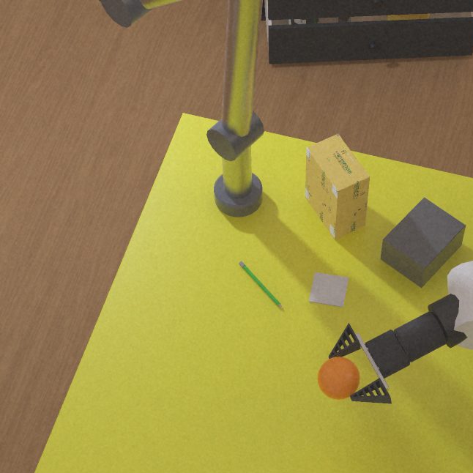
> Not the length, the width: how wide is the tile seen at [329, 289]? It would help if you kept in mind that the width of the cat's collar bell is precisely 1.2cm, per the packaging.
6cm
